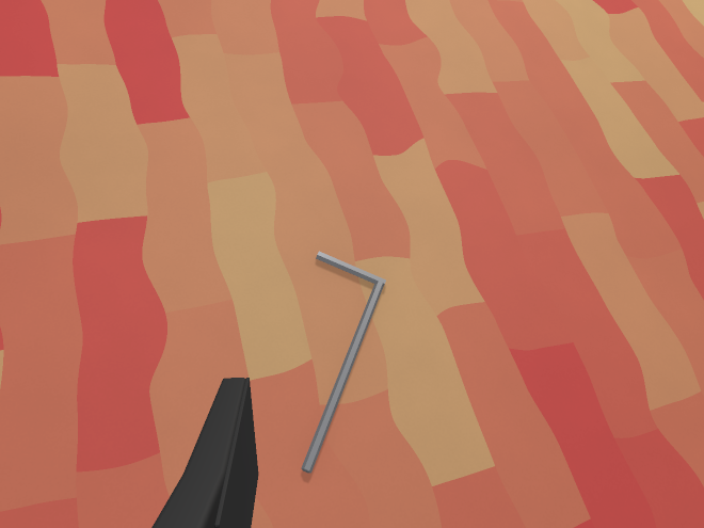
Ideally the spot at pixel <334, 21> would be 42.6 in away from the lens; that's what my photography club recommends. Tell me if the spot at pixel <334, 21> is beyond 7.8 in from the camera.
Yes
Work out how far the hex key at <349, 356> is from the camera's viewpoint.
~7.6 in
